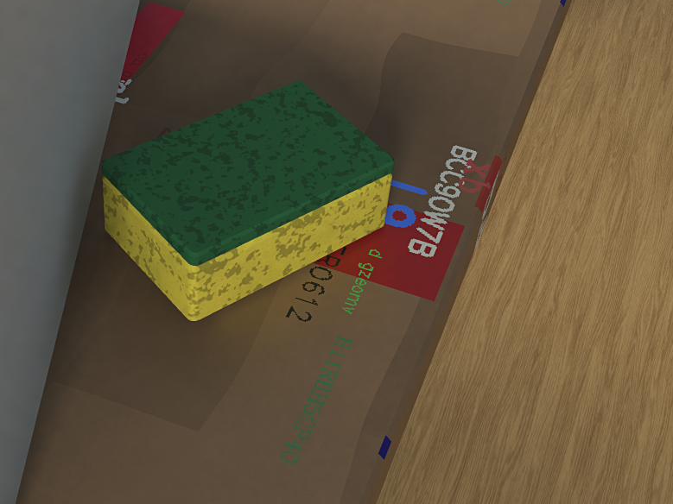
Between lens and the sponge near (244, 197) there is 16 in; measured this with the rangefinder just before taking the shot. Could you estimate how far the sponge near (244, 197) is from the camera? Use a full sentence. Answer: In camera coordinates, the sponge near (244, 197) has a depth of 16 in.
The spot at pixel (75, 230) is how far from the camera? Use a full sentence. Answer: The camera is separated from the spot at pixel (75, 230) by 16.5 in.
